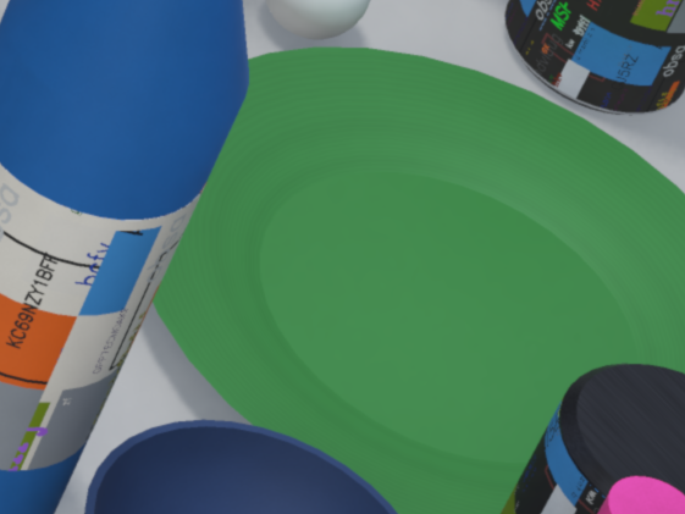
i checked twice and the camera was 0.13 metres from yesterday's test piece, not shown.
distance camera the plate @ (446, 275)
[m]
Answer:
1.8 metres
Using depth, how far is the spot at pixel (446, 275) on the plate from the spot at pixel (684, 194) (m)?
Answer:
0.1 metres
